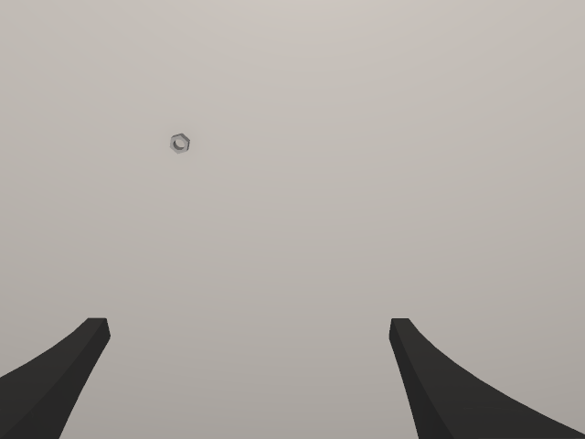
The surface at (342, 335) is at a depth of 39 cm.
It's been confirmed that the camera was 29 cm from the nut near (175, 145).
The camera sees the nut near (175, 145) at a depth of 29 cm.
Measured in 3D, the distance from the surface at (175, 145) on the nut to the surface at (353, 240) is 17 cm.
